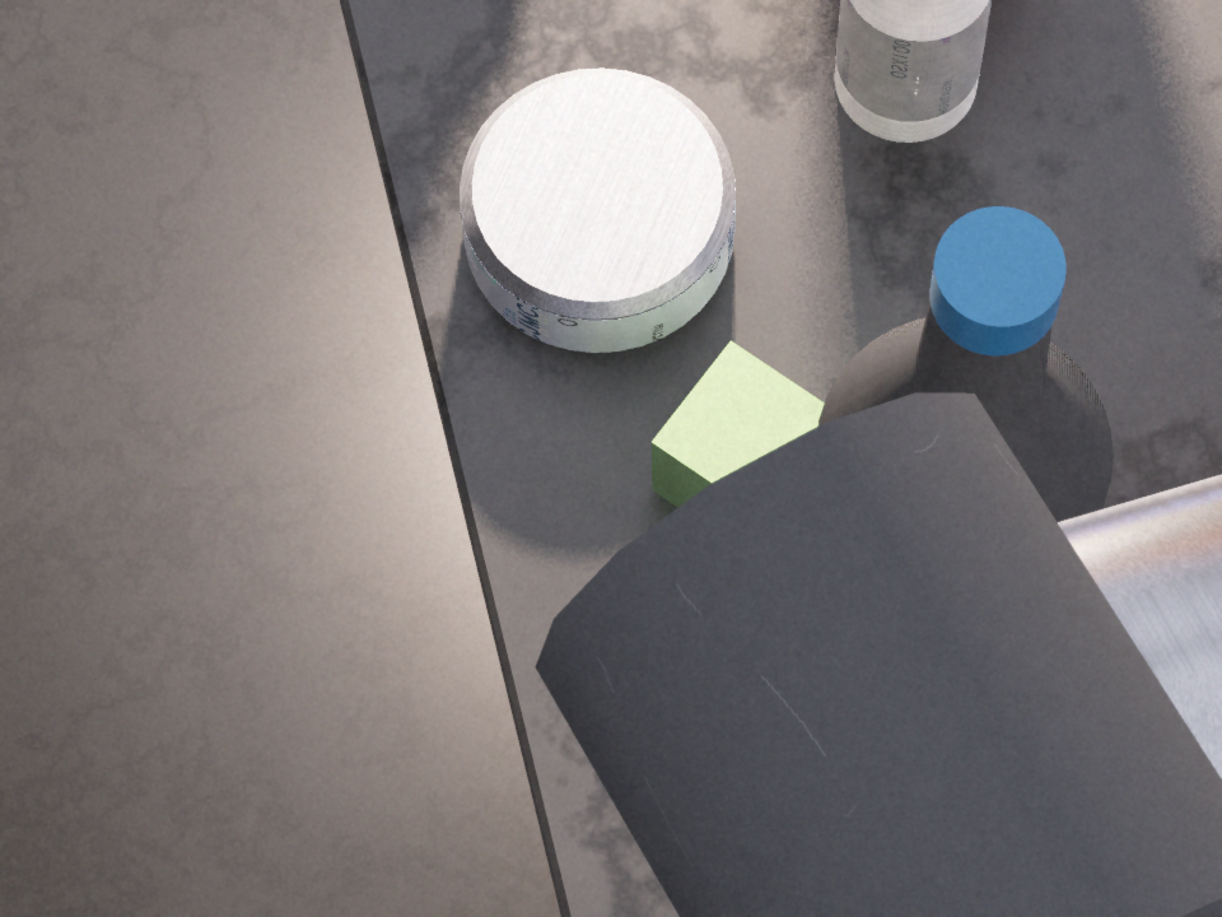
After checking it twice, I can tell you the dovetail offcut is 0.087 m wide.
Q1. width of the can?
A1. 0.084 m

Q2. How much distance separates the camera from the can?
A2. 1.171 m

